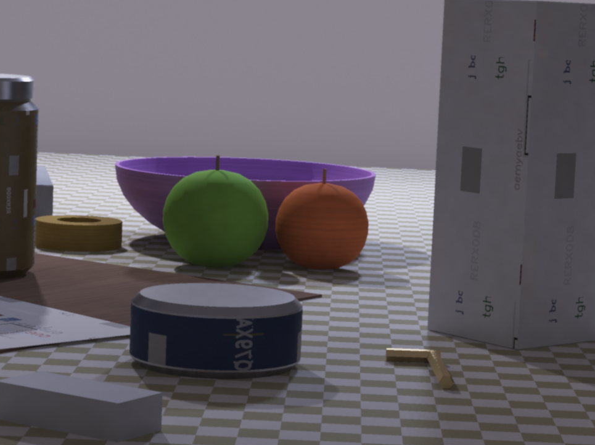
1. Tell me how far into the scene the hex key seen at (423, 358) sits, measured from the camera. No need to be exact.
99 cm
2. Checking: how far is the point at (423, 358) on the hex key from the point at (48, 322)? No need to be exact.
21 cm
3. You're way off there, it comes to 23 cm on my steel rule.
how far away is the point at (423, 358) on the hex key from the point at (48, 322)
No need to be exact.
23 cm
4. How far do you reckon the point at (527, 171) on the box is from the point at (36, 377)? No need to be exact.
35 cm
